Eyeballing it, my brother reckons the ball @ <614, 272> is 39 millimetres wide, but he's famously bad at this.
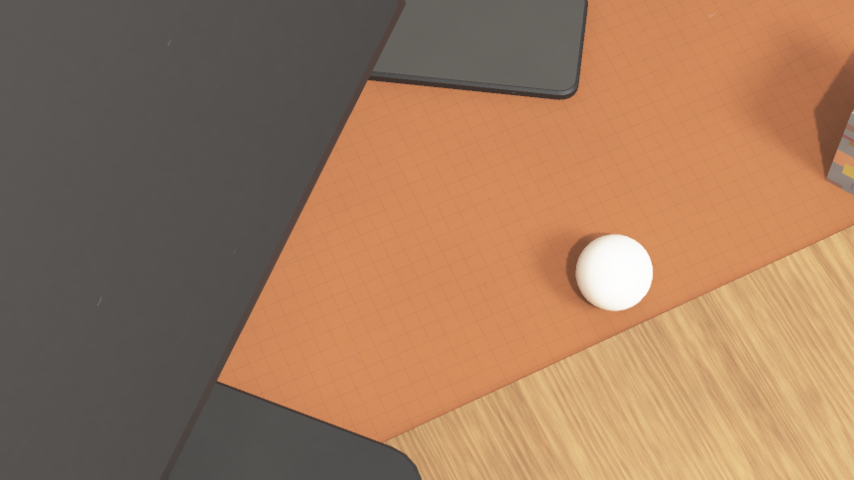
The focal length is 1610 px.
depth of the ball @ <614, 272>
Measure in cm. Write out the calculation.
Physical size: about 3.9 cm
Endpoints: (576, 272), (652, 272)
Size in pixels = 652 - 576 = 76 px
Distance from the camera = focal length * physical size / size in pixels = 1610 * 3.9 / 76 = 82.6 cm
